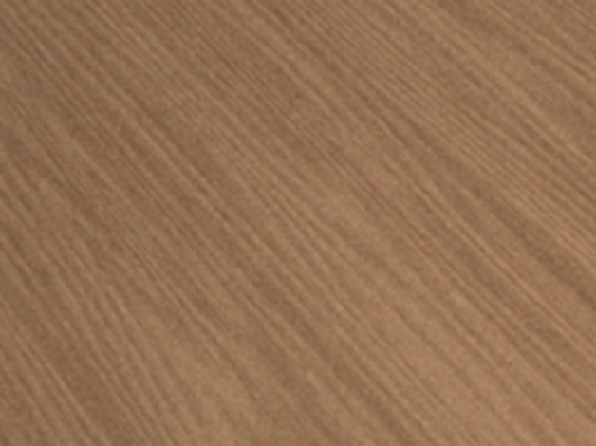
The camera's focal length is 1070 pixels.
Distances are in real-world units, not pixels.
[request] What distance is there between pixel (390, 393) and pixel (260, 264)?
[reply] As the crow flies, pixel (390, 393) to pixel (260, 264) is 2.8 in.
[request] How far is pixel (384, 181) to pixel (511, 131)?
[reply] Measured point to point, pixel (384, 181) and pixel (511, 131) are 2.1 in apart.
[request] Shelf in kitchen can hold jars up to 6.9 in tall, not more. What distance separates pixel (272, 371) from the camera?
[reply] Measured from the camera, pixel (272, 371) is 15 in away.
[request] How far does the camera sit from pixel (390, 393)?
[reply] Pixel (390, 393) is at a depth of 14.6 in.
